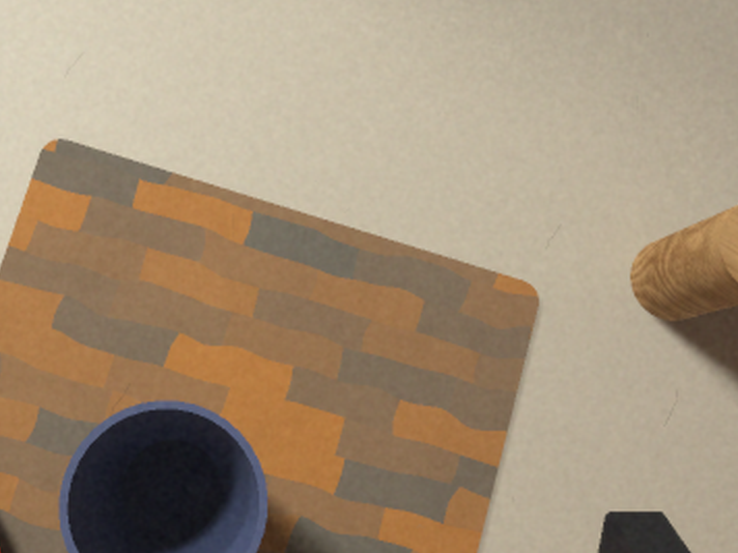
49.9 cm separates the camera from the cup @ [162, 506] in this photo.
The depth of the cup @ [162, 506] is 49.9 cm.
